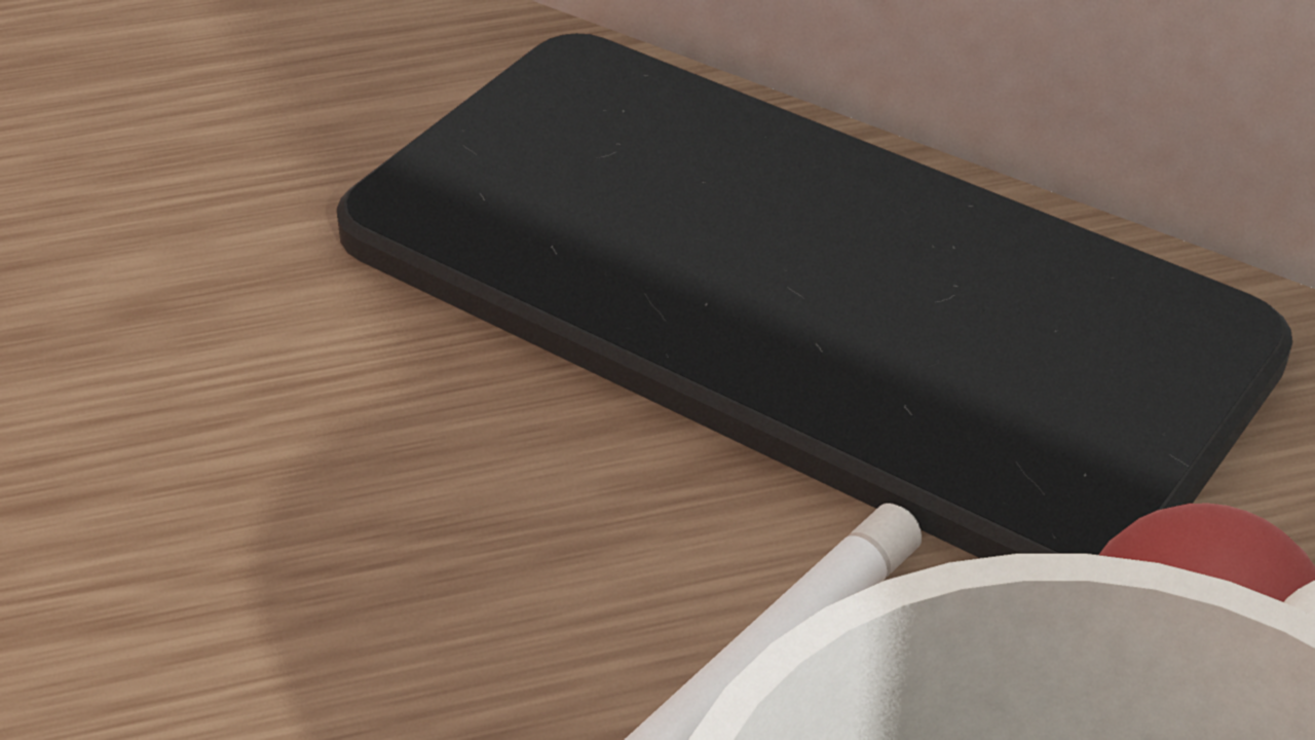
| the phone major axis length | 0.16 m. |
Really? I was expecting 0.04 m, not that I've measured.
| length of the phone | 0.16 m. |
